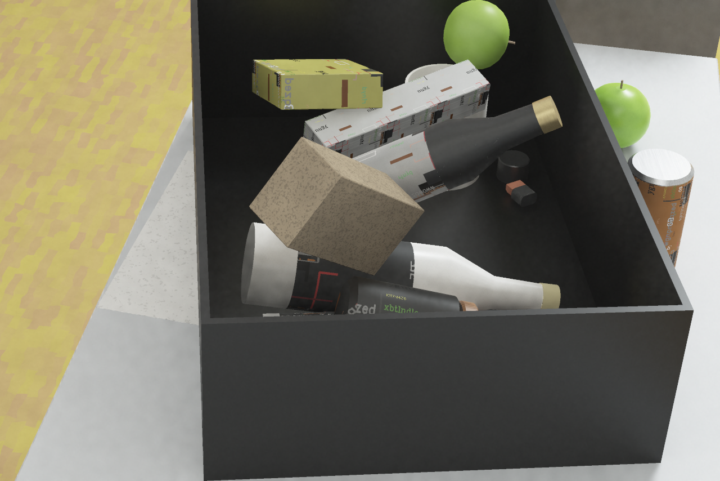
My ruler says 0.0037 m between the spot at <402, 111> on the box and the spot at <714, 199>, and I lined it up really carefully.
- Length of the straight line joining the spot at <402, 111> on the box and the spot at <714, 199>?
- Roughly 0.39 m. The 0.0037 m figure must have the wrong number or unit.
